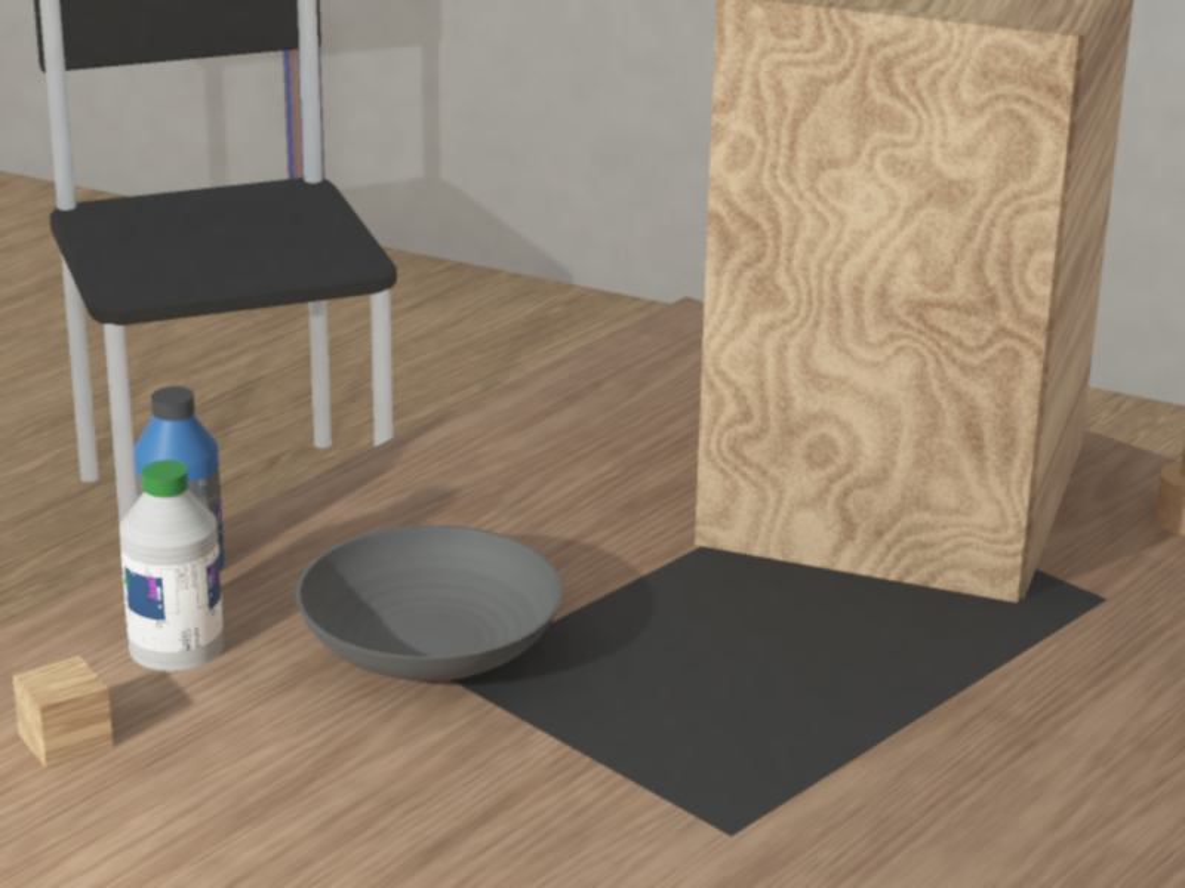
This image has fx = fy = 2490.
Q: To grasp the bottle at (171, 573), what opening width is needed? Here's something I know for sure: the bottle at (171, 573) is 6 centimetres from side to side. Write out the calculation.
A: Actual span = 6.0 cm (your figure)
Answer: 6.0 cm
